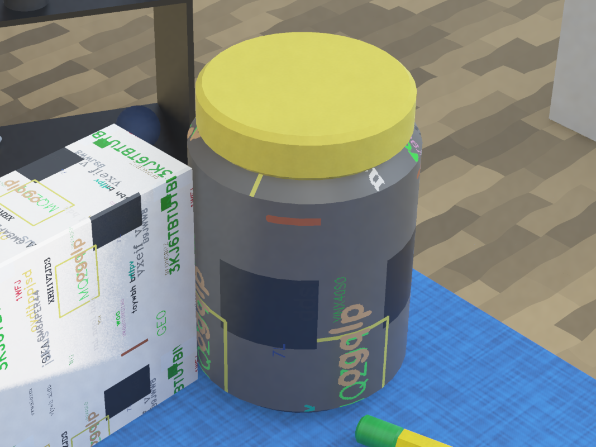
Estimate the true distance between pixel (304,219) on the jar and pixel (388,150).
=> 1.2 inches
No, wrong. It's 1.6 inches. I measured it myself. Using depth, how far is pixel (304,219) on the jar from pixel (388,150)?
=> 1.6 inches
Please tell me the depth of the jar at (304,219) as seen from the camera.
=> 21.7 inches
